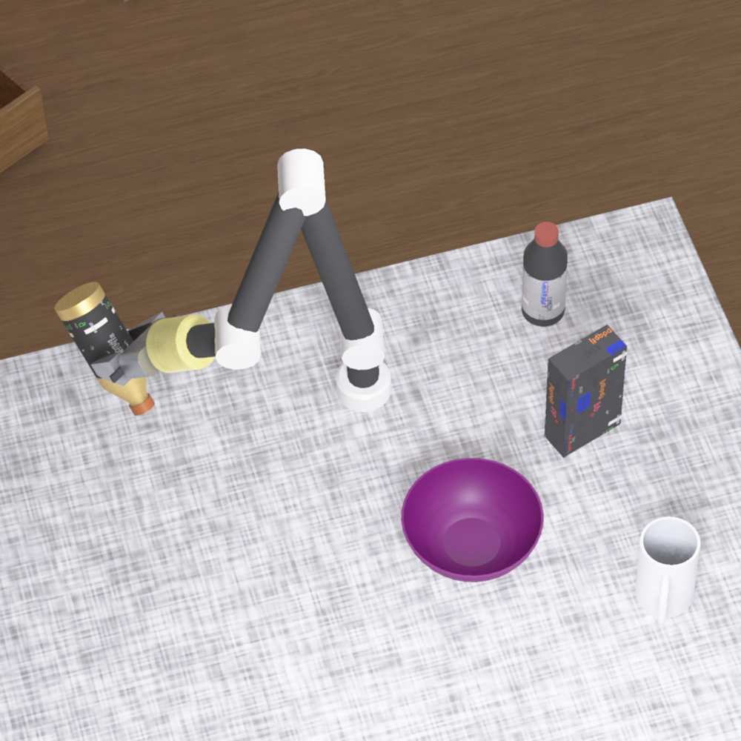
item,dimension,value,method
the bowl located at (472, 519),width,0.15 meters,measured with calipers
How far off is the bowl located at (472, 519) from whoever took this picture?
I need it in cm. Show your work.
Actual size ≈ 15.0 cm (from the question)
Edge pixels: (401, 520), (543, 520)
Size in pixels = 543 - 401 = 142 px
Focal length ≈ 3020 px
Distance from the camera = focal length × actual size / size in pixels = 3020 × 15.0 / 142 = 319.0 cm
